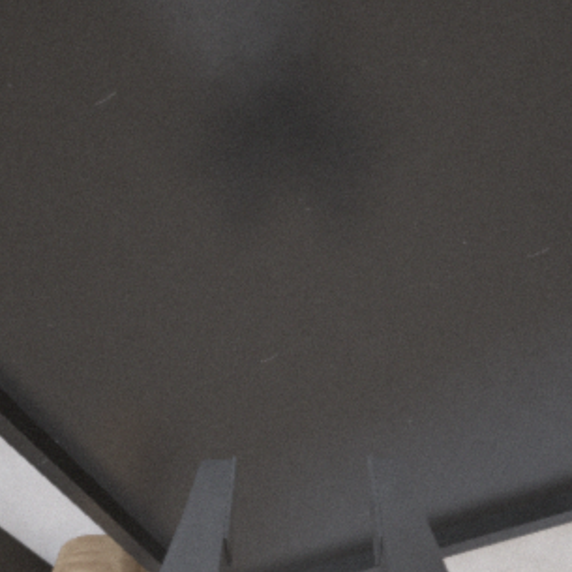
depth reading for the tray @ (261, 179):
163 millimeters.
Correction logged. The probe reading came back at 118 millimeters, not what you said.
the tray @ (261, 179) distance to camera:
118 millimeters.
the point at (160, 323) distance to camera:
134 millimeters.
